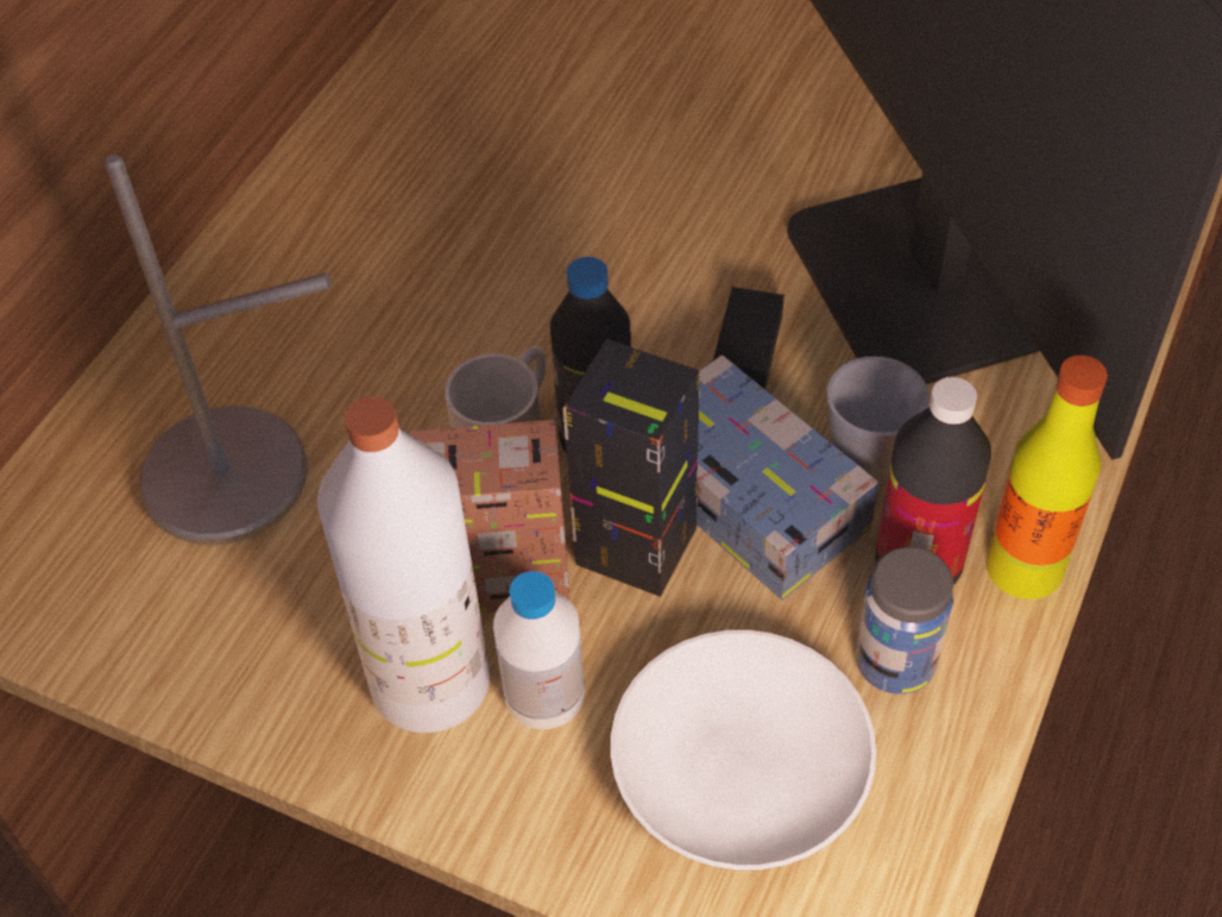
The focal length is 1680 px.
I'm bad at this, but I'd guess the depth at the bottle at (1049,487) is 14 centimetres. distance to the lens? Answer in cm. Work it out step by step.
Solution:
Actual size ≈ 5.8 cm
Edges: (1011, 463), (1093, 490)
Apparent size = √((1093 − 1011)² + (490 − 463)²) = 86 px
Distance from the camera = focal length × actual size / apparent size = 1680 × 5.8 / 86 = 113.3 cm
